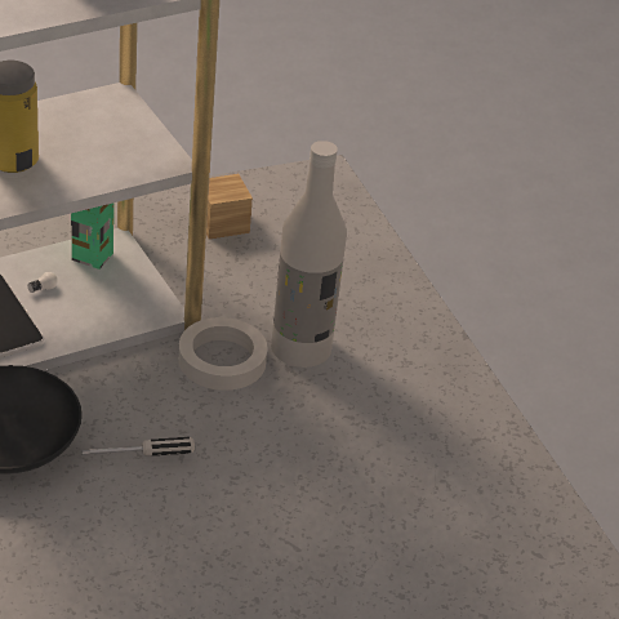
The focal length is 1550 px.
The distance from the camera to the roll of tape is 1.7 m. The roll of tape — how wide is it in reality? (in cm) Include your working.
Depth = 170.0 cm (as stated)
Endpoints: (178, 353), (266, 353)
Size in pixels = 266 - 178 = 88 px
Real size = depth * size in pixels / focal length = 170.0 * 88 / 1550 = 9.7 cm
